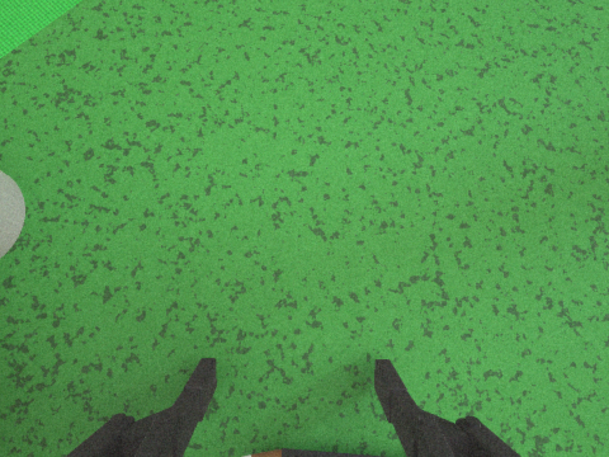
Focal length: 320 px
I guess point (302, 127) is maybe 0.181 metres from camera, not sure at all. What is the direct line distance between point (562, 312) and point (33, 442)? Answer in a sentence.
They're about 0.261 metres apart.

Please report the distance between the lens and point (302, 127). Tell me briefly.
Roughly 0.179 metres.

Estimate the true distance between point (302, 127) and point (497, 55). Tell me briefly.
Approximately 0.13 metres.

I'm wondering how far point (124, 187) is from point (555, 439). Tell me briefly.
Estimated: 0.247 metres.

